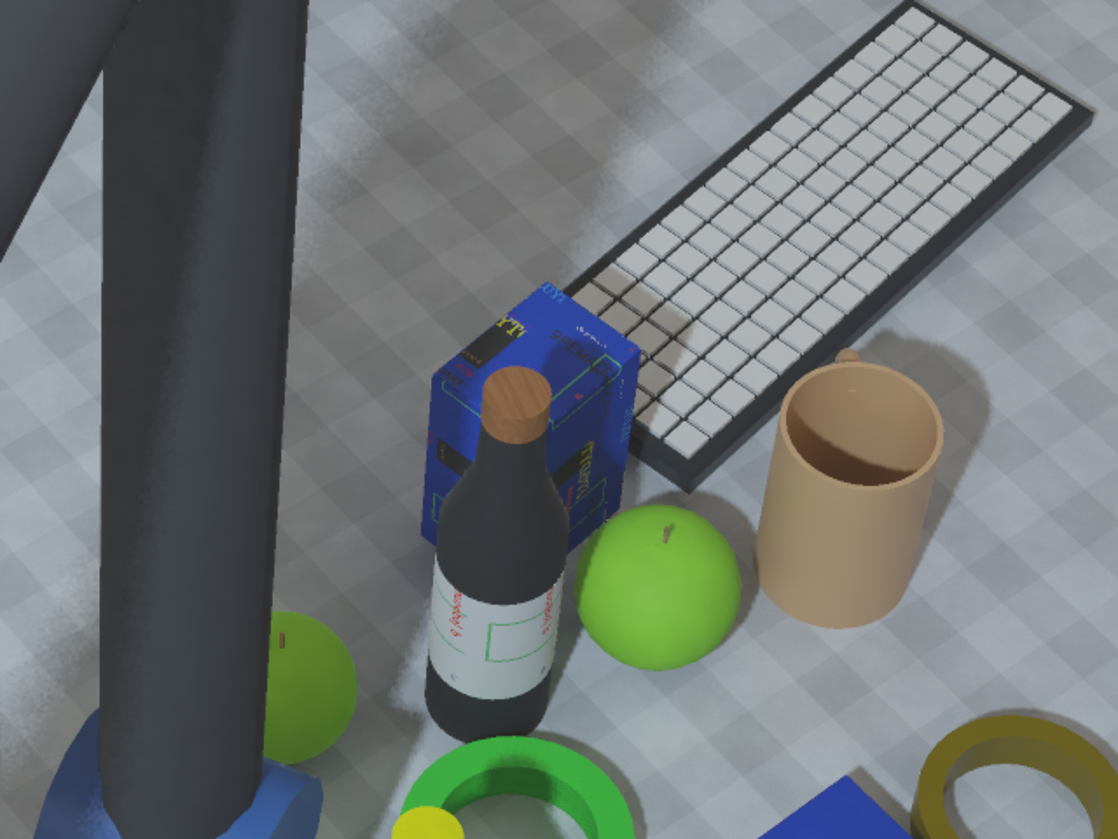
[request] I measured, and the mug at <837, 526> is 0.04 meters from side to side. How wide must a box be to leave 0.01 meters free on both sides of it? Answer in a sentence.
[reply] That would be 0.06 meters.
